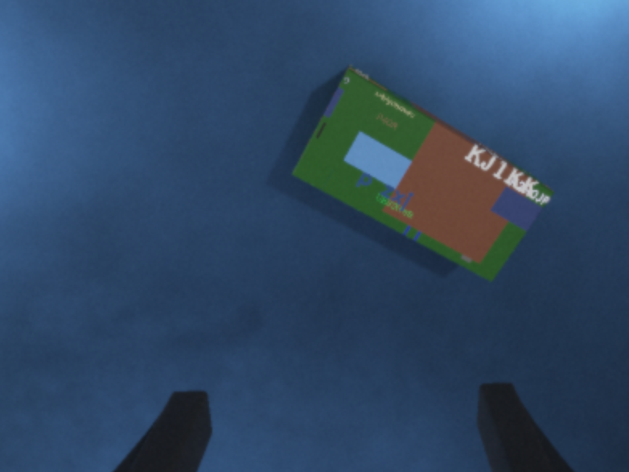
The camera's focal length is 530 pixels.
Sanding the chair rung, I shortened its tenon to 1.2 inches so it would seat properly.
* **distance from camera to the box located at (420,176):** 9 inches
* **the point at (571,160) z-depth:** 10 inches
